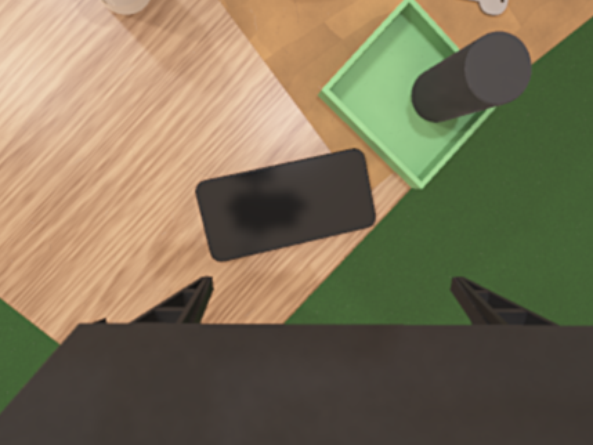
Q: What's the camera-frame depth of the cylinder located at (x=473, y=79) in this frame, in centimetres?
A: roughly 23.5 centimeters
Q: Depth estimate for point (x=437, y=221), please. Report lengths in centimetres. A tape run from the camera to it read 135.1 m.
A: That 135.1 m doesn't fit this picture. I'd estimate 135.1 centimeters.
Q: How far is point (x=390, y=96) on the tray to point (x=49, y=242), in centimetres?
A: roughly 32.8 centimeters
